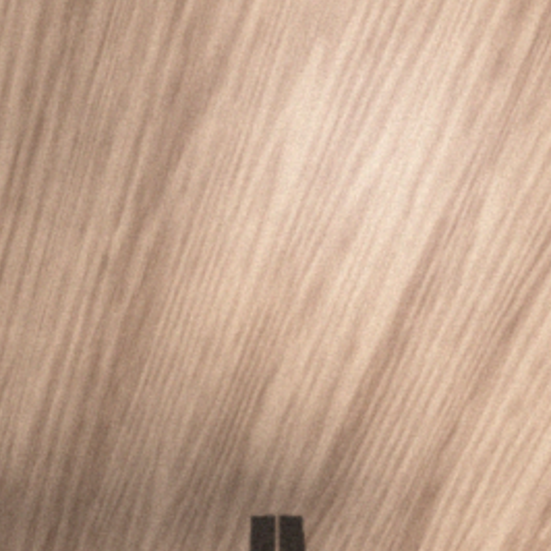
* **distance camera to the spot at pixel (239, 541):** 17.8 cm
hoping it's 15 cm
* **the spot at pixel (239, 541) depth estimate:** 17.8 cm
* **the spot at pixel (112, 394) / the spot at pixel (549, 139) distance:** 12.2 cm
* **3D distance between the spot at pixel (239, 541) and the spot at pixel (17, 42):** 13.6 cm
